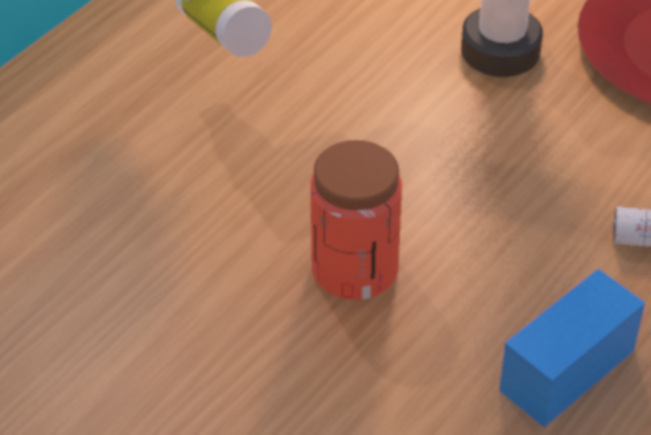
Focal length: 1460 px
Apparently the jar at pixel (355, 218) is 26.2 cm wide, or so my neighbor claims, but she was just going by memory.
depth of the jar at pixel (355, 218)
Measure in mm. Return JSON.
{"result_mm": 1194}
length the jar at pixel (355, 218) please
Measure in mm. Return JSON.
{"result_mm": 141}
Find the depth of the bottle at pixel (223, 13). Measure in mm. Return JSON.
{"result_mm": 1289}
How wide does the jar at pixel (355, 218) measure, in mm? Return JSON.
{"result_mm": 75}
